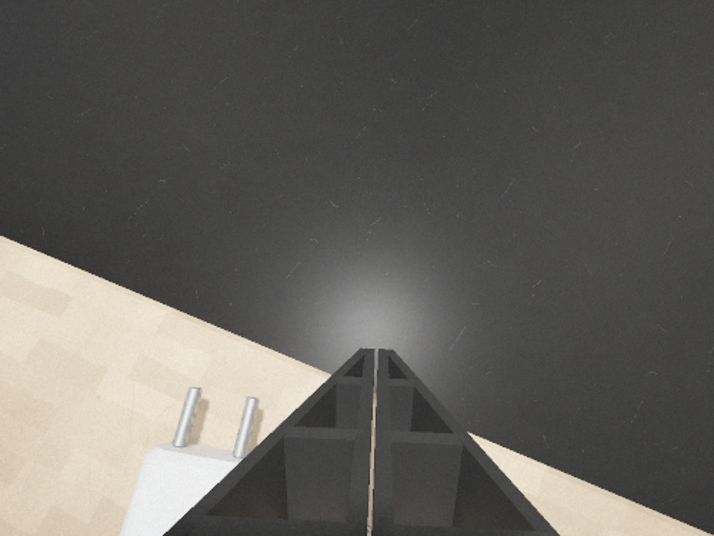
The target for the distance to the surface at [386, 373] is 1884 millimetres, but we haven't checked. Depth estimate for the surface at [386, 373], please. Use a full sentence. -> Relative to the camera, the surface at [386, 373] sits at a depth of 100 millimetres.
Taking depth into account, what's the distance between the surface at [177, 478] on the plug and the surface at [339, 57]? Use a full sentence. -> Between the surface at [177, 478] on the plug and the surface at [339, 57], the distance is 1117 millimetres.
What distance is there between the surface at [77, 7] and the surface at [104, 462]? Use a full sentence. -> Going straight from the surface at [77, 7] to the surface at [104, 462] covers 1411 millimetres.
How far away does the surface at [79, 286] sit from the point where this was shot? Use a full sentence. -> Along the camera's viewing axis, the surface at [79, 286] is 150 millimetres out.
